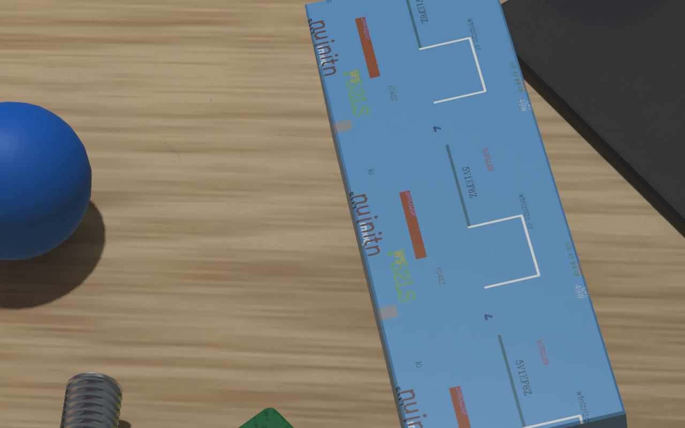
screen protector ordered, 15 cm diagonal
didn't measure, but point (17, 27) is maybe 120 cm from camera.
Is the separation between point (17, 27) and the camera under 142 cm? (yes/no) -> Yes
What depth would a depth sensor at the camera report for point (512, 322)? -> Approx. 85.8 cm
